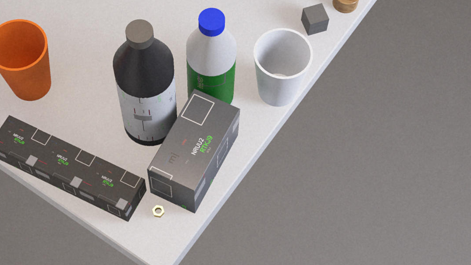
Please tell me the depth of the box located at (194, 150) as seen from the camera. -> 98.1 cm from the camera.
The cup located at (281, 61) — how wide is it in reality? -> Around 7 cm, I'd say.
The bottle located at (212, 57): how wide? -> The bottle located at (212, 57): about 5.8 cm.
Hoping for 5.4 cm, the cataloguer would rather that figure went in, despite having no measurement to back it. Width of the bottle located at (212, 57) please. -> Somewhere near 5.8 cm.
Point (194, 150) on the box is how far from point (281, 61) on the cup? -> Just about 19.2 cm.
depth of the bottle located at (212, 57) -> The depth is 95.3 cm.
